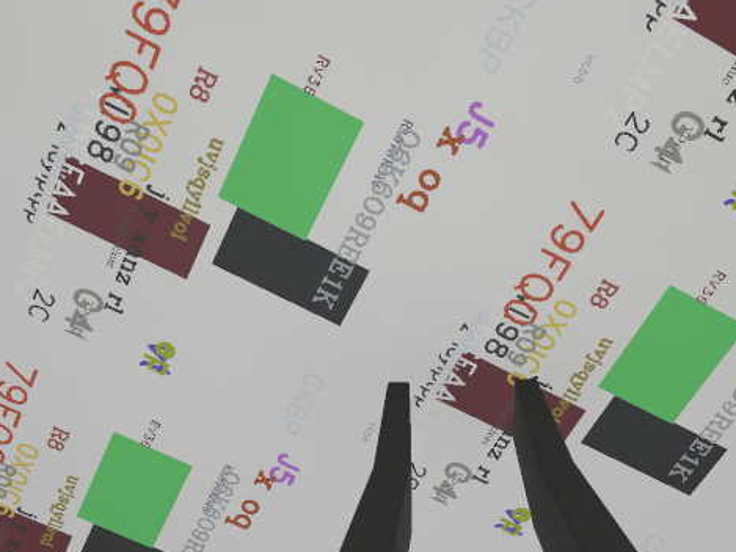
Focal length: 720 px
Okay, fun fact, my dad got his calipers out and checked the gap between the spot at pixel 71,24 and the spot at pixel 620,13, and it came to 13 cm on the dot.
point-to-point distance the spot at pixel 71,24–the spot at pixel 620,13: 13 cm.
